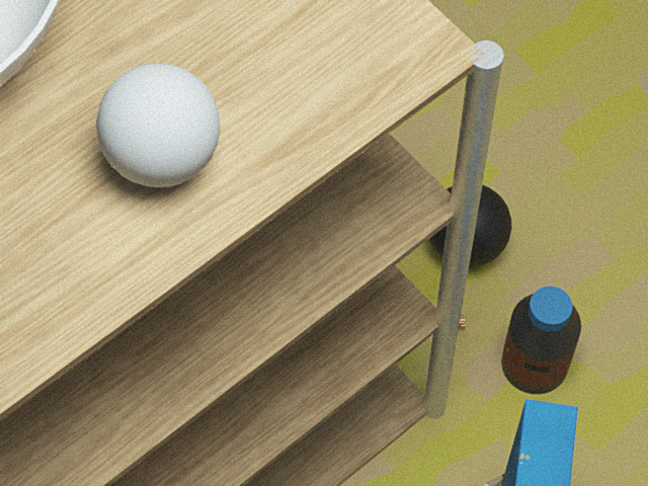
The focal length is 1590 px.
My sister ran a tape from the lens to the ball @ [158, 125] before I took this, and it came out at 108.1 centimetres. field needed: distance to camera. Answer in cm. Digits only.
108.1

